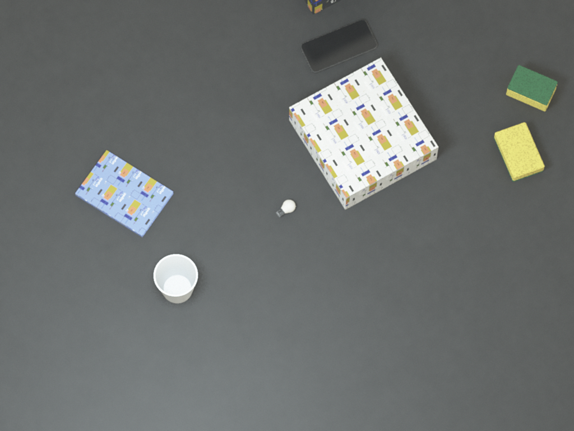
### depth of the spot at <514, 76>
17.8 feet

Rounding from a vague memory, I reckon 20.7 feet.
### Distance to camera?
17.8 feet

